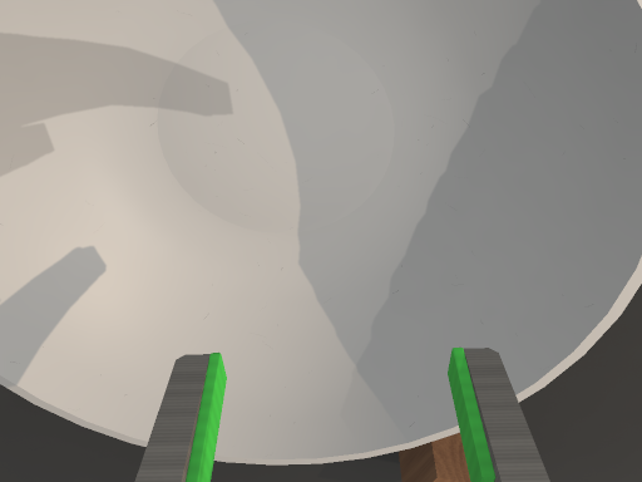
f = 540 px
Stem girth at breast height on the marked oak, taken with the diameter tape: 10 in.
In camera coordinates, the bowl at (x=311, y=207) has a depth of 6.3 in.
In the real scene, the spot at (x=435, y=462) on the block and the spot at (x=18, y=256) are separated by 6.6 in, point to point.
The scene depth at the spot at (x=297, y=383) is 6.6 in.
